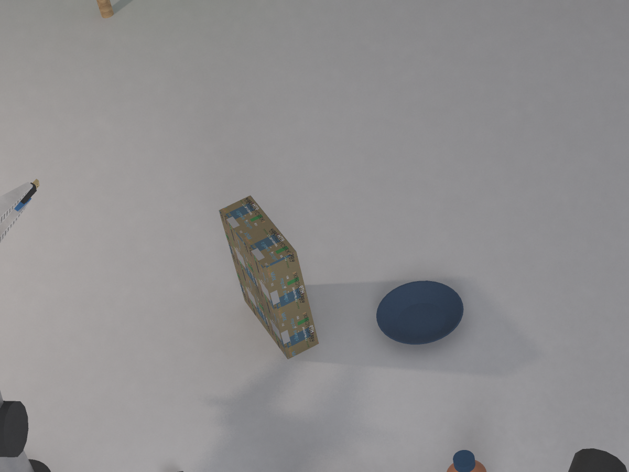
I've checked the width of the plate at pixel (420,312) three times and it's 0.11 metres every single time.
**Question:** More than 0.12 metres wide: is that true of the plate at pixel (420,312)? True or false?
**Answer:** False

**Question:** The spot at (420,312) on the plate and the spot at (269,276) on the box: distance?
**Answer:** 0.23 metres

